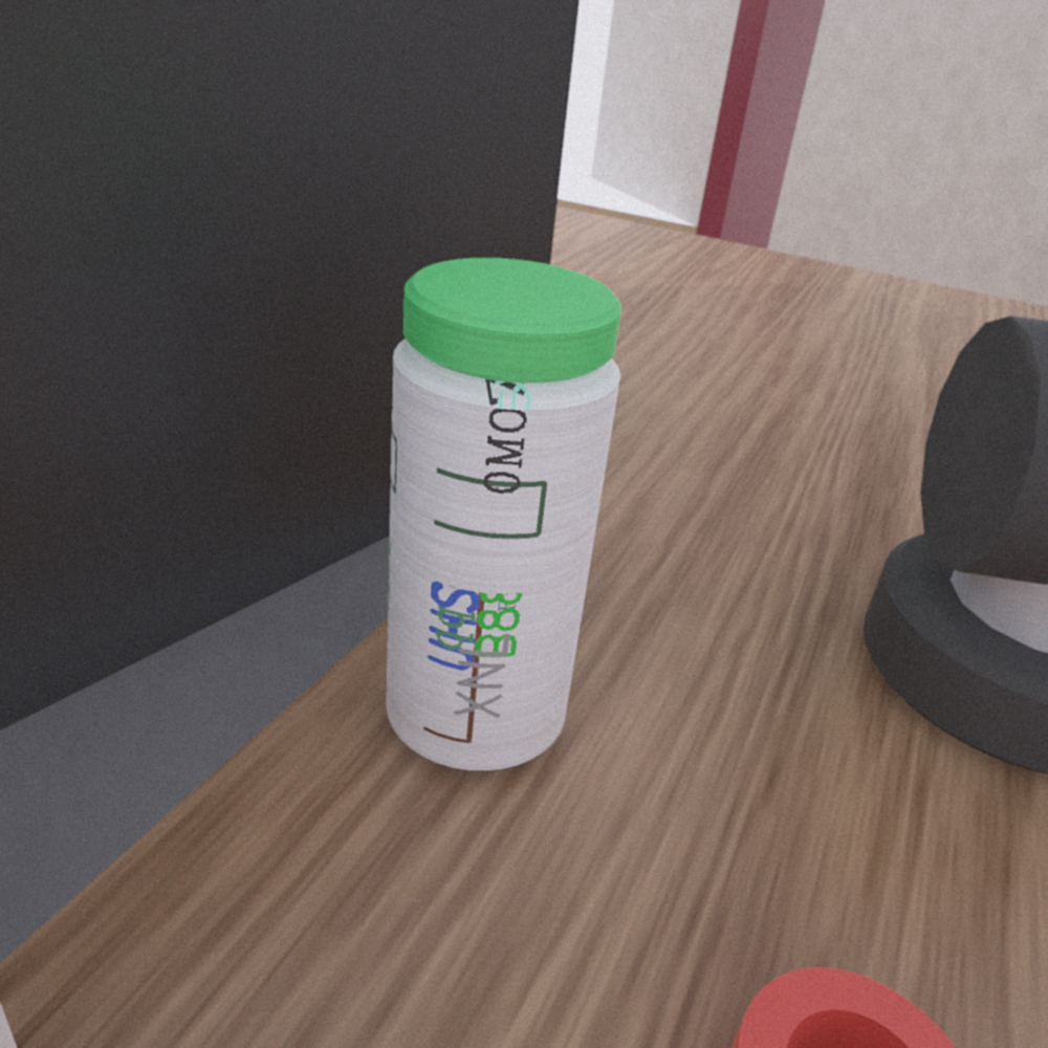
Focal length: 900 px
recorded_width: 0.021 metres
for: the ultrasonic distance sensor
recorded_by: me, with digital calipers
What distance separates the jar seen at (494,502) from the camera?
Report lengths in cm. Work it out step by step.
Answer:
Actual size ≈ 5.7 cm
Endpoints: (390, 511), (597, 516)
Apparent size = √((597 − 390)² + (516 − 511)²) = 207 px
Depth = focal length × actual size / apparent size = 900 × 5.7 / 207 = 24.8 cm
